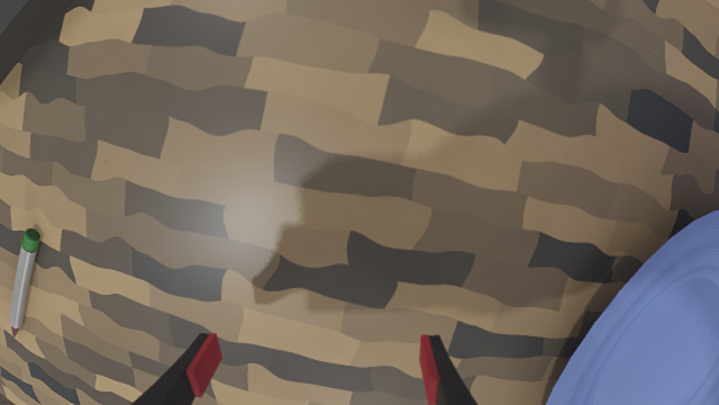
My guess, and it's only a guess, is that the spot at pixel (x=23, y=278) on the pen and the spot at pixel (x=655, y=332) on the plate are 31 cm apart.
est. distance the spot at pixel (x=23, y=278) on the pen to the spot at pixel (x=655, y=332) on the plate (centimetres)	35.4
